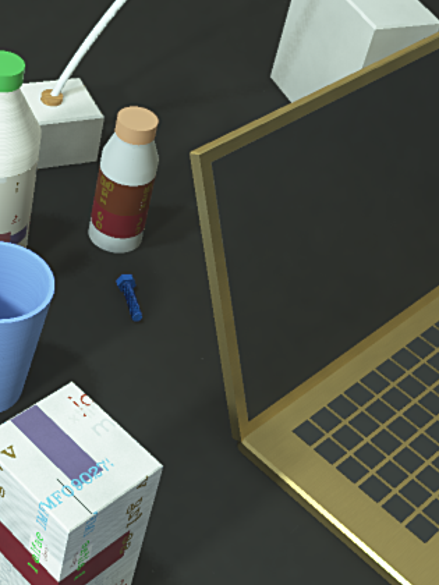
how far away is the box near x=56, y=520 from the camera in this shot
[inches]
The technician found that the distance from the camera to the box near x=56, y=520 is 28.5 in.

28.5

